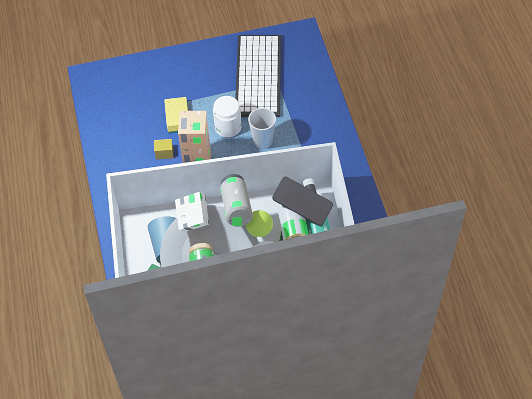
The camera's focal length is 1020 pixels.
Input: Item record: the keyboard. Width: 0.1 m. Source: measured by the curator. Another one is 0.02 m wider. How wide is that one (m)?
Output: 0.12
